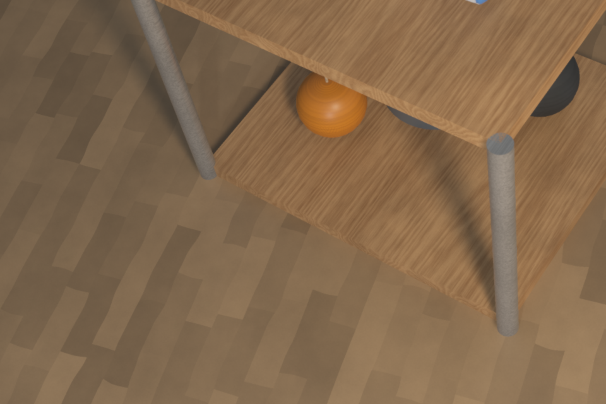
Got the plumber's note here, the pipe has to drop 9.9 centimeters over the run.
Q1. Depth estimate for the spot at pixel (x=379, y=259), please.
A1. Roughly 102.5 centimeters

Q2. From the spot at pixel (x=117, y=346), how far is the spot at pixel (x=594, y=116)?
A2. Roughly 45.3 centimeters

